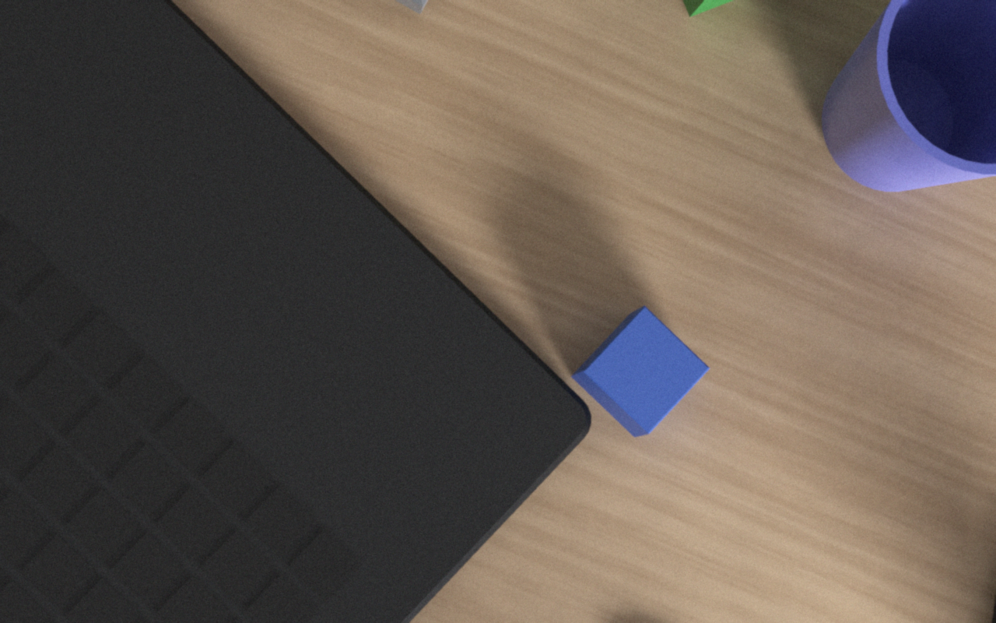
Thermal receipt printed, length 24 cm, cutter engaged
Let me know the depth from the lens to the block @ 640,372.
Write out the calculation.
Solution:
Real size ≈ 3.2 cm
Edges: (605, 409), (675, 335)
Apparent size = √((675 - 605)² + (409 - 335)²) = 102 px
Focal length ≈ 2360 px
Distance from the camera = focal length × real size / apparent size = 2360 × 3.2 / 102 = 74.0 cm
